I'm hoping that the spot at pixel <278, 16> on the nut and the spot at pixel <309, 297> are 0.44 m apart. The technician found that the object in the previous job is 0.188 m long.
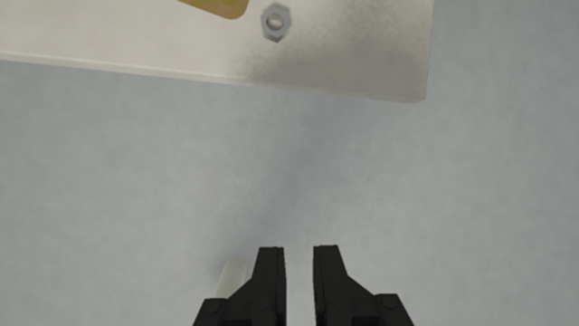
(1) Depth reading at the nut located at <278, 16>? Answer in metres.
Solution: 0.285 m
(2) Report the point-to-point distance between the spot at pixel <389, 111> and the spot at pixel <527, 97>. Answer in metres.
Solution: 0.638 m
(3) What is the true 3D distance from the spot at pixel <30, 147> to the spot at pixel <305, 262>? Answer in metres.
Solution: 1.167 m
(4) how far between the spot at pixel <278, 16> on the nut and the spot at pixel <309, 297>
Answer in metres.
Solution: 1.19 m
